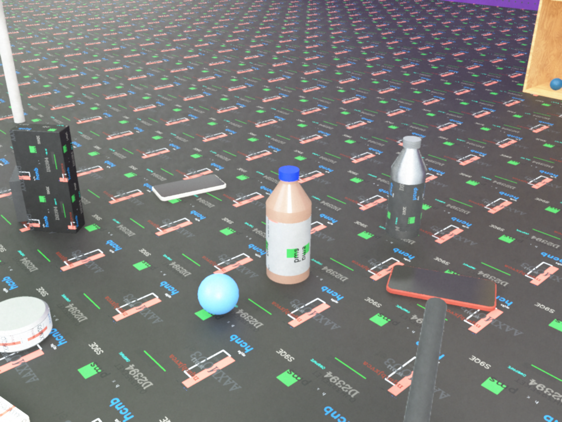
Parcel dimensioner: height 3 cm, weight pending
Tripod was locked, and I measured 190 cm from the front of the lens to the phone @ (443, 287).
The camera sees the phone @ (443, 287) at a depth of 190 cm.
